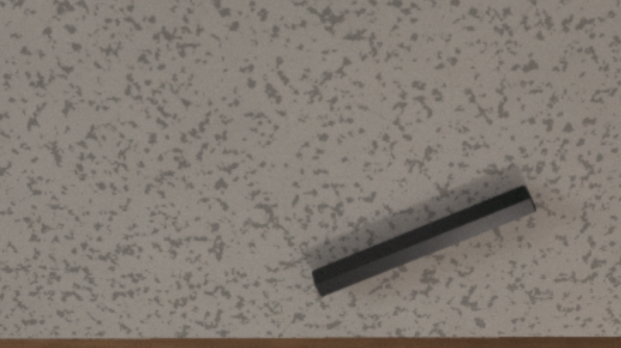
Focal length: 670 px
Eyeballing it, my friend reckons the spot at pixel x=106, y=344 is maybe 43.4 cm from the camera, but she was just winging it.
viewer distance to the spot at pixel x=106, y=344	59.2 cm
